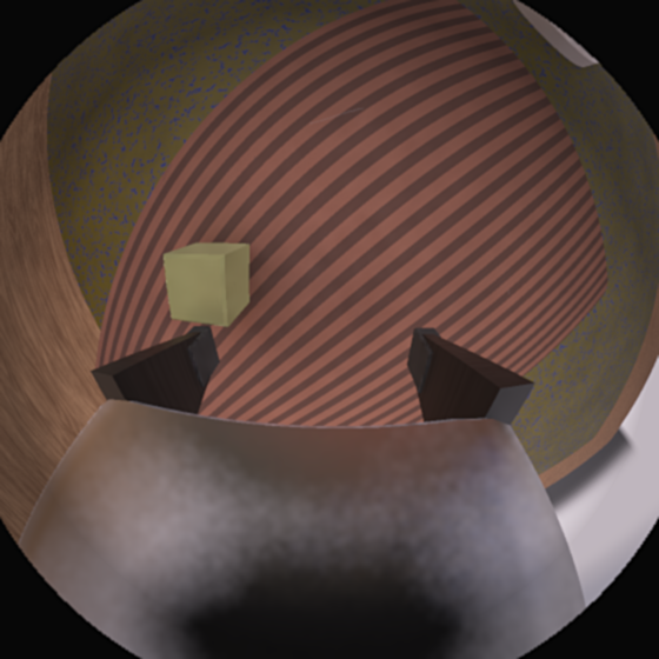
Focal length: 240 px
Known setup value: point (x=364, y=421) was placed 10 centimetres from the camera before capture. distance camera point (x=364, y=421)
10 centimetres.
